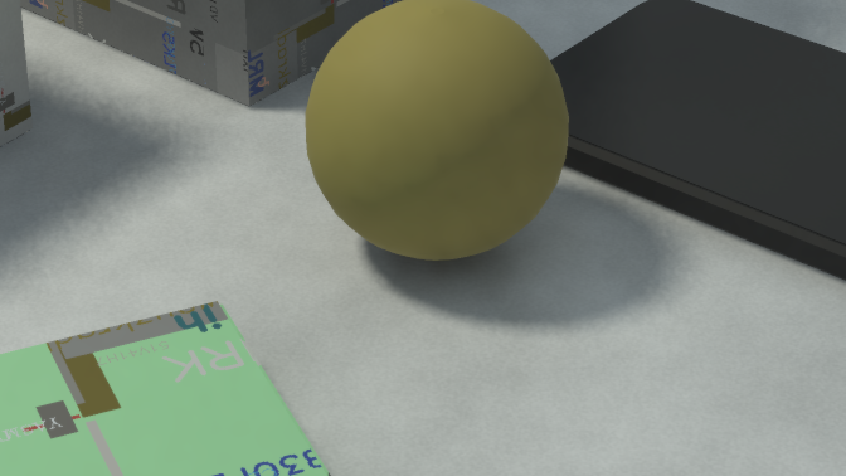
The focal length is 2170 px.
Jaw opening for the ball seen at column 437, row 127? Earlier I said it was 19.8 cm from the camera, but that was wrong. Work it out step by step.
Distance ≈ 43.7 cm
Edges: (344, 221), (529, 36)
Size in pixels = √((529 − 344)² + (221 − 36)²) = 262 px
True size = distance × size in pixels / focal length = 43.7 × 262 / 2170 = 5.3 cm
